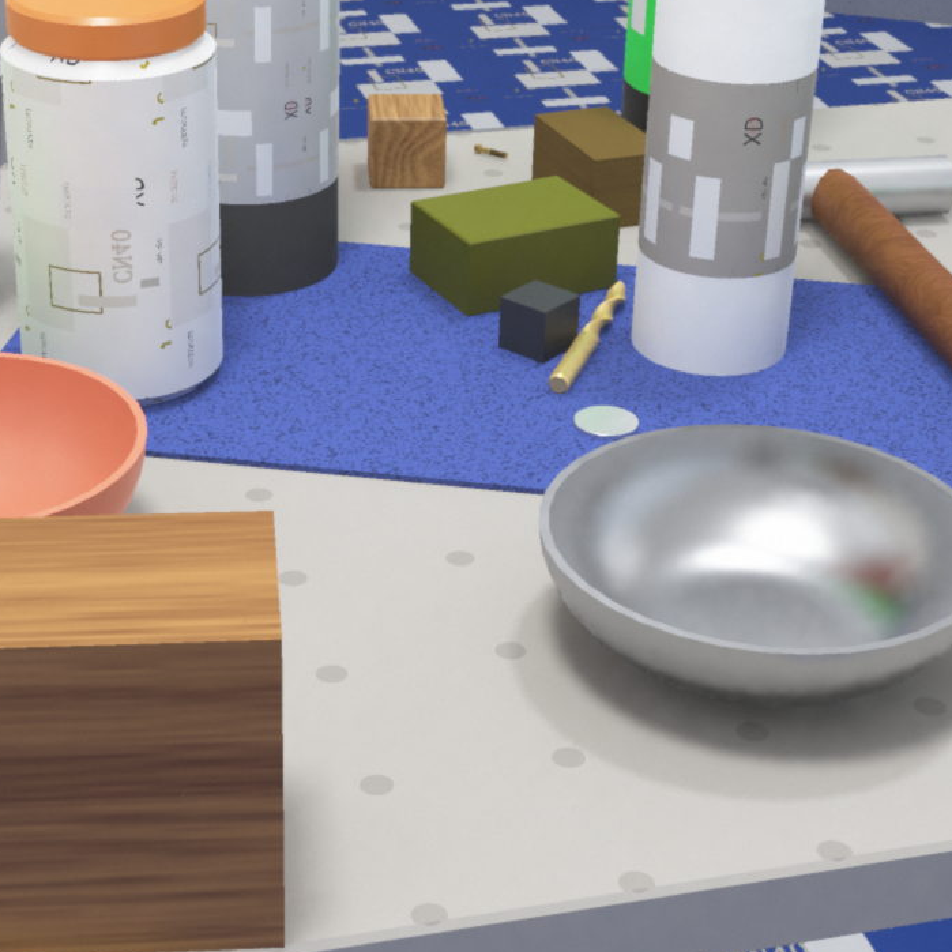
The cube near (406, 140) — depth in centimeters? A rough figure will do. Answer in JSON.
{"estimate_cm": 98}
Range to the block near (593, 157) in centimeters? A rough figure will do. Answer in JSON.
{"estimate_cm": 93}
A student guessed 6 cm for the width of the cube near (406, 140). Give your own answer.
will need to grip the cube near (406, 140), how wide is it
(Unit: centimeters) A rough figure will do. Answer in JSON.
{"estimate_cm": 4}
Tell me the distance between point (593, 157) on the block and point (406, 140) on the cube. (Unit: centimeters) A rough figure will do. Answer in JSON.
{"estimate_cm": 9}
